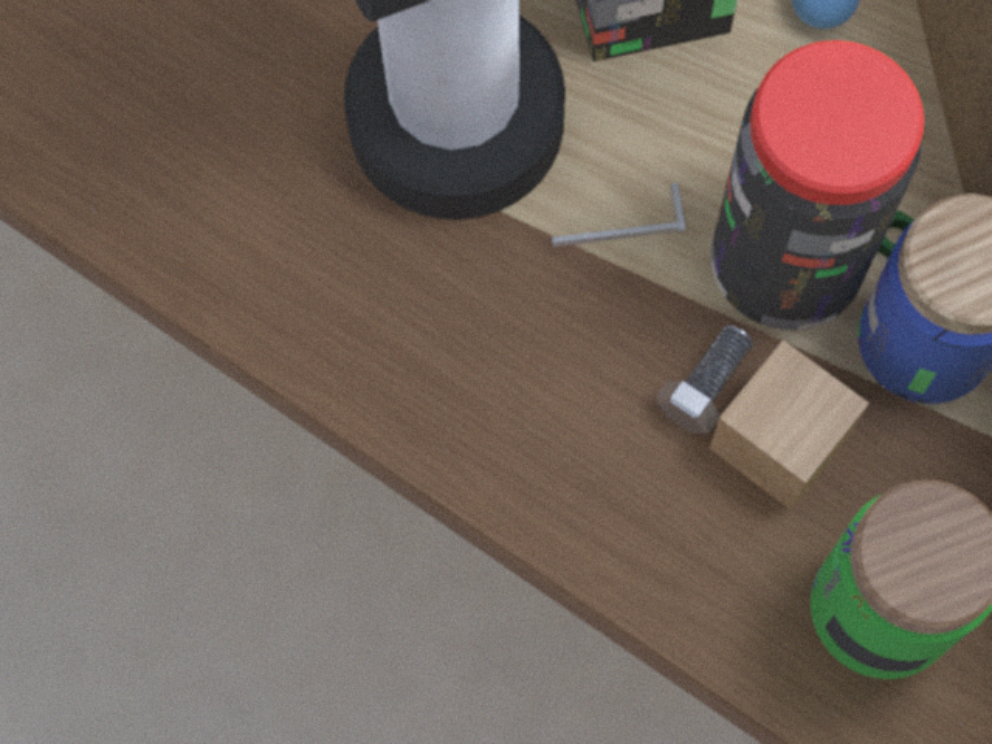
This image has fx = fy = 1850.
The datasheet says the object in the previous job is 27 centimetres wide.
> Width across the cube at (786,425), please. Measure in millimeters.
Approximately 47 mm
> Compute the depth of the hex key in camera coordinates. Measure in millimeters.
Approximately 857 mm
